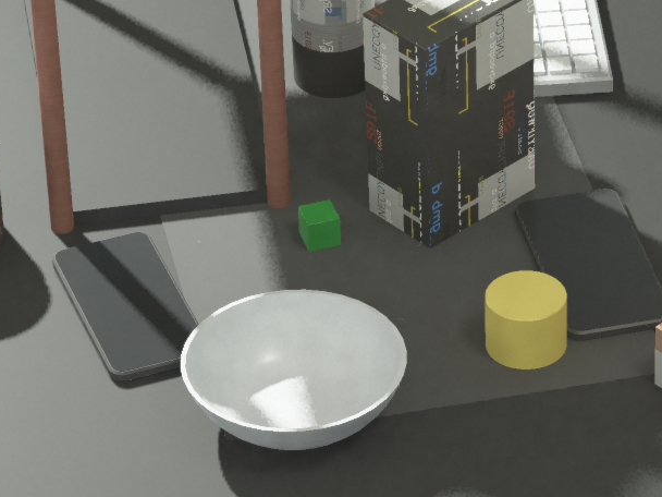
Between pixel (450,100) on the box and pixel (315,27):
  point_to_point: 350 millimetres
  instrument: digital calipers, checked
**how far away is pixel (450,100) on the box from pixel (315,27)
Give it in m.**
It's 0.35 metres, as stated.

